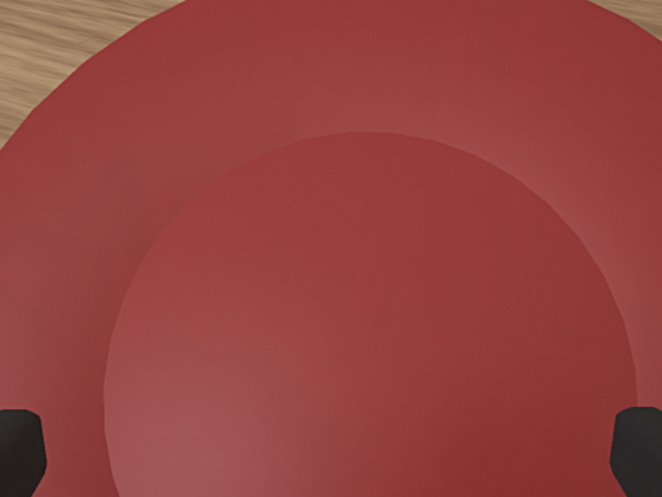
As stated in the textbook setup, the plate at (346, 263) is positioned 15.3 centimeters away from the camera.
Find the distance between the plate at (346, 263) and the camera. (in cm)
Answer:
15.3 centimeters
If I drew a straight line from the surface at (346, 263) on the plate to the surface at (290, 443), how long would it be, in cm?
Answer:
4.3 centimeters
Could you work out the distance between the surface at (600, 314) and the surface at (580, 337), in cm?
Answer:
0.7 centimeters
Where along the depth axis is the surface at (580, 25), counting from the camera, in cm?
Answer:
15.2 centimeters
